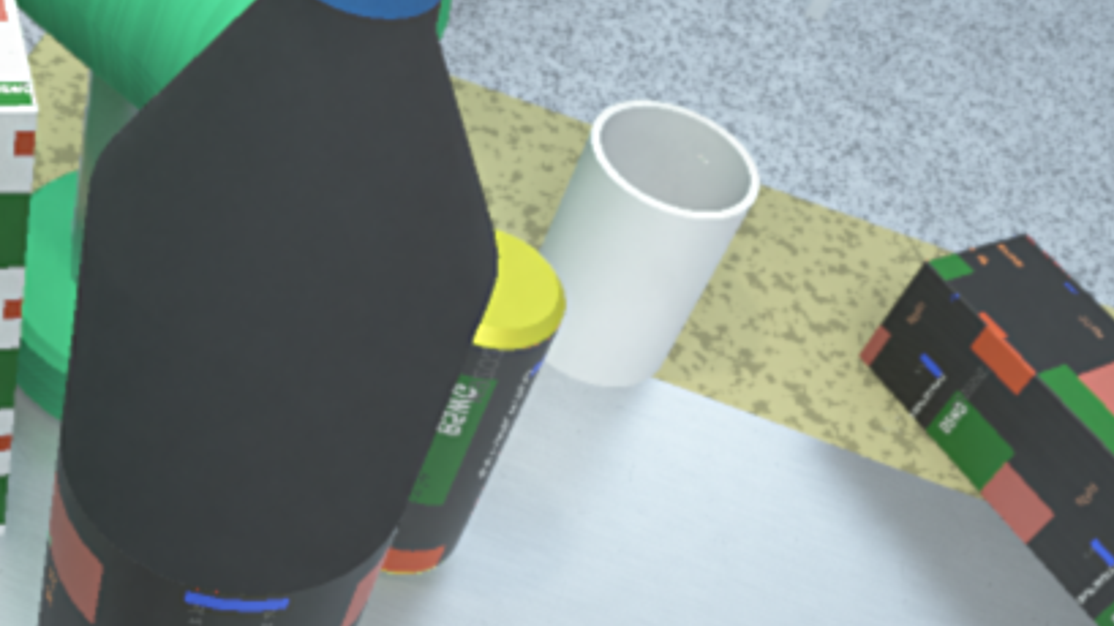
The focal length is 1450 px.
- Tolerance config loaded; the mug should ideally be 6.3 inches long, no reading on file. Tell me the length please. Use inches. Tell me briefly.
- Probably 4.8 inches.
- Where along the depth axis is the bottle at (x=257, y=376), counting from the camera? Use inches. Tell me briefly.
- Estimated at 10.9 inches.
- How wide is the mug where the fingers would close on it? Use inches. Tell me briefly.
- Just about 2.6 inches.
